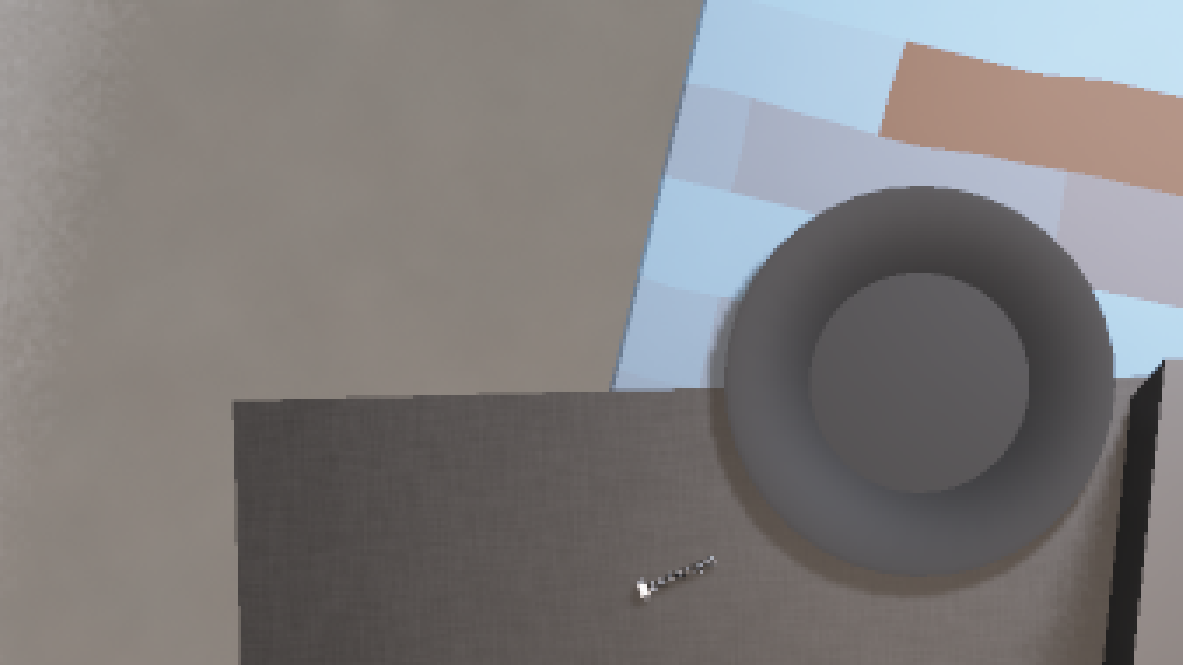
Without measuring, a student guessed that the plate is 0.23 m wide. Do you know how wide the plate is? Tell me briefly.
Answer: Something like 0.17 m.
